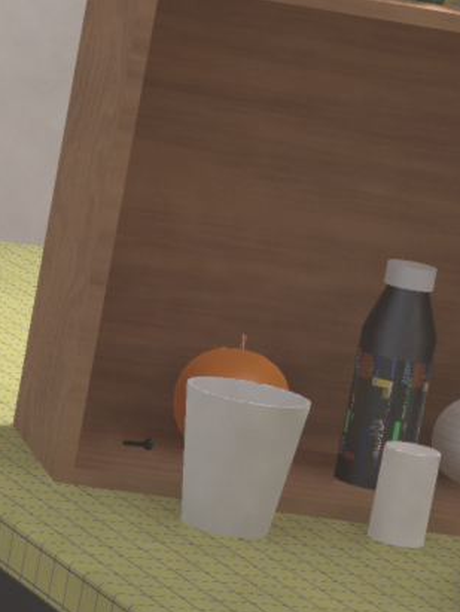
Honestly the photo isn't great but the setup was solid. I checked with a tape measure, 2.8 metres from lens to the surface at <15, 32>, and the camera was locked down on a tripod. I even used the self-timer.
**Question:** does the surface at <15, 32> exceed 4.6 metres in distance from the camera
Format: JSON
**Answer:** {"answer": false}

